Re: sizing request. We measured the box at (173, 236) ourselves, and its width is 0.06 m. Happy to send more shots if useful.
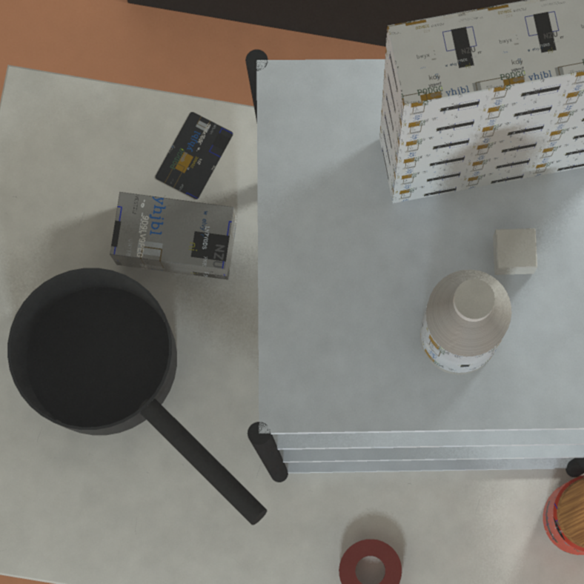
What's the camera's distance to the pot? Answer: About 1.63 m.
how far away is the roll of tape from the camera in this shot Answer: About 1.61 m.
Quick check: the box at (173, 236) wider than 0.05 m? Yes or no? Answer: Yes.
